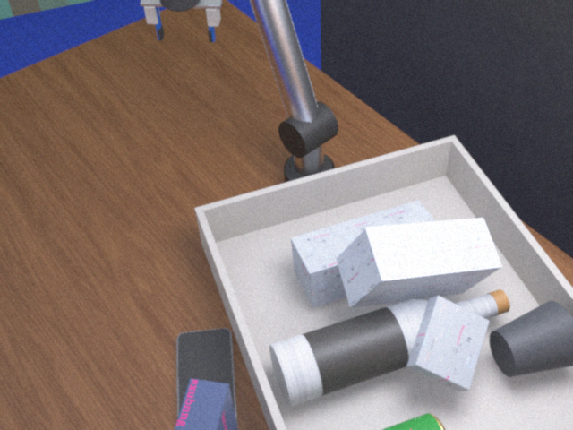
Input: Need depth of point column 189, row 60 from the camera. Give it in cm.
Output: Roughly 136.9 centimetres
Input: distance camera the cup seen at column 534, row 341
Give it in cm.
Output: Roughly 85 centimetres
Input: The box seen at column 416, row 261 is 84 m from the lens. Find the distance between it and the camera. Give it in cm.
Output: I think there's been a mix-up: it looks like 84 centimetres, not 84 m.
